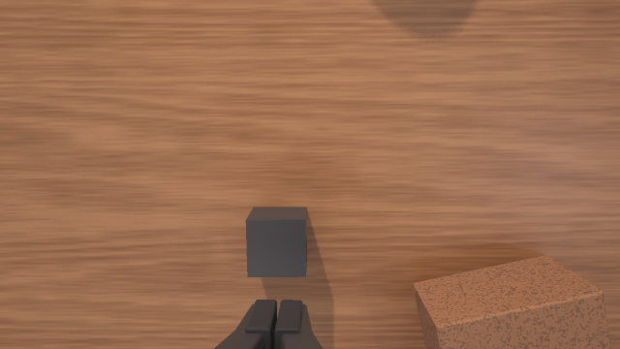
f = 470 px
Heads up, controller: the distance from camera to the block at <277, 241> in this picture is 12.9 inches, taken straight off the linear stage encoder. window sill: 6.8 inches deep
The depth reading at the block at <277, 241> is 12.9 inches.
